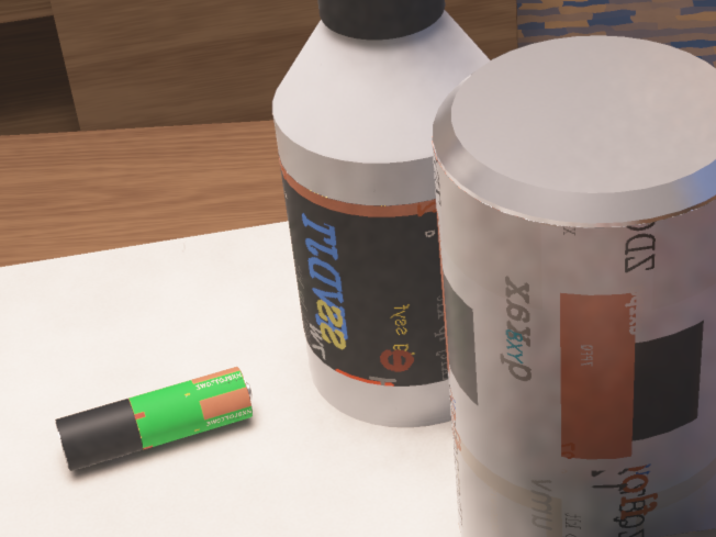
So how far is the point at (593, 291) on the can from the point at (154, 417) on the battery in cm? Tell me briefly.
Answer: It's about 15.6 centimetres.
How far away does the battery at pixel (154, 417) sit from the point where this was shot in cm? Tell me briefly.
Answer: Maybe 41.9 centimetres.
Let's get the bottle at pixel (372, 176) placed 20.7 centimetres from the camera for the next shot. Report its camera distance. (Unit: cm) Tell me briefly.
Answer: The bottle at pixel (372, 176) sits about 37.5 centimetres away.
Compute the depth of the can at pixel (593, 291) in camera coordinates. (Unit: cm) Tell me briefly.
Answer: Its depth is about 30.2 centimetres.
